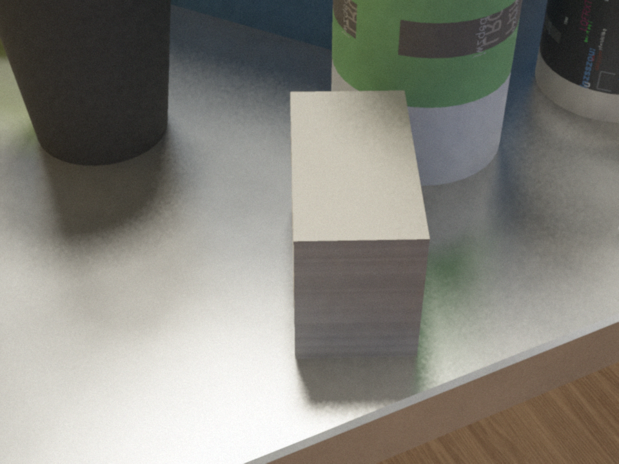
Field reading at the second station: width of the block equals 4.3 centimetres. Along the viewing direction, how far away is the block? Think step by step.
Actual size ≈ 4.3 cm (given)
Opposite edges: (292, 225), (426, 222)
Size in the image = √((426 - 292)² + (225 - 222)²) = 134 px
Focal length ≈ 1010 px
Depth = focal length × actual size / size in the image = 1010 × 4.3 / 134 = 32.4 cm
